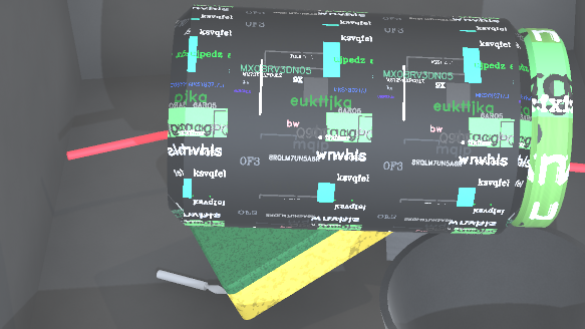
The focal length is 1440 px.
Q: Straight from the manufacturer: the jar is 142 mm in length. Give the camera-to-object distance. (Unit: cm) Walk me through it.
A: Real size ≈ 14.2 cm, as given
Endpoints: (169, 114), (572, 126)
Size in pixels = √((572 - 169)² + (126 - 114)²) = 403 px
Depth = focal length × real size / size in pixels = 1440 × 14.2 / 403 = 50.7 cm
